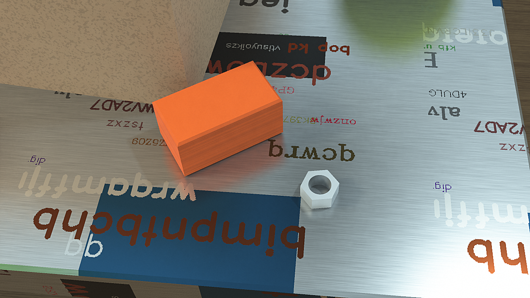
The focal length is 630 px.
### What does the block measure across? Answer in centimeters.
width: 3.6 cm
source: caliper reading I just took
From what you told me, 3.6cm.

